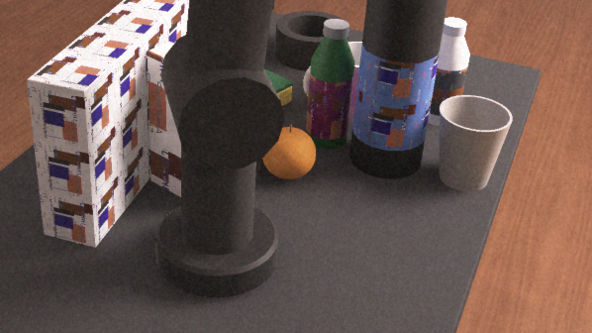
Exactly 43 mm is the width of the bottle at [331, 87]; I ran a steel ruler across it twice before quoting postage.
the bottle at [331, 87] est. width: 43 mm.
